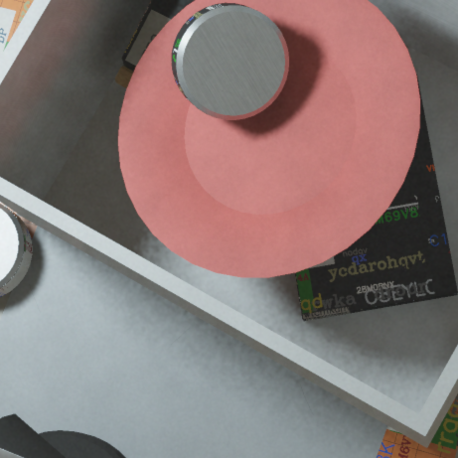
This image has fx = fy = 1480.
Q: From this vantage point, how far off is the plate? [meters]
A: 1.12 meters or so.
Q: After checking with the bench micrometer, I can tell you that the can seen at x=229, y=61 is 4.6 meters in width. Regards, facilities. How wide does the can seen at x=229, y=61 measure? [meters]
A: 4.6 meters can't be right. It looks like about 0.087 meters.
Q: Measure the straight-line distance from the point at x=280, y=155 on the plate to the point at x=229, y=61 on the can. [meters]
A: That's roughly 0.083 meters.
